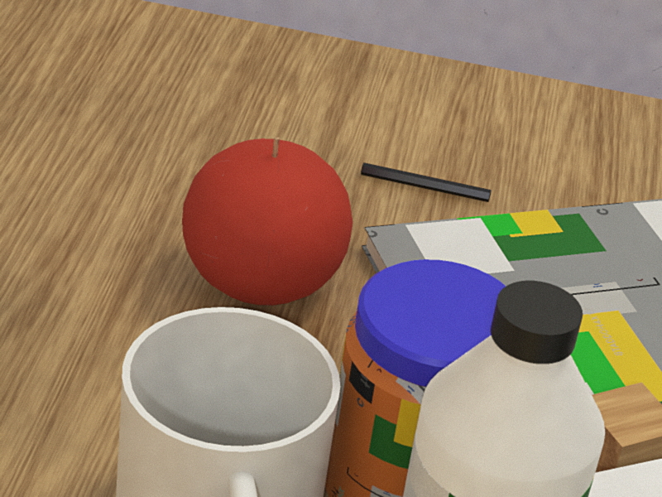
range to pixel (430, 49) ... 45.9 in
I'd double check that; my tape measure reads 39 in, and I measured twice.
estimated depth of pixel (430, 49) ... 39 in
